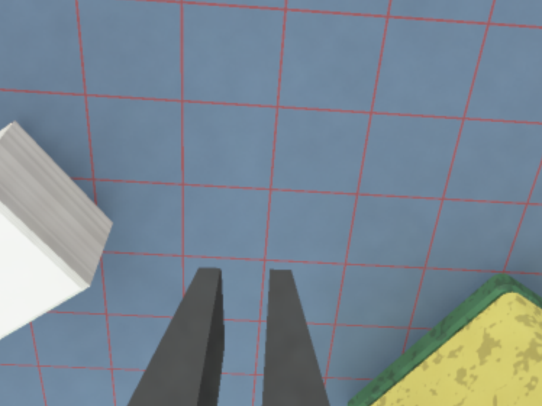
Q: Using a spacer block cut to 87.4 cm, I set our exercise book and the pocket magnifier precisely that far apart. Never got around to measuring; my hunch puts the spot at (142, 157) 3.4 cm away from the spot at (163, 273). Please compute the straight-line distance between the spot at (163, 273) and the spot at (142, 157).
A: 3 cm.
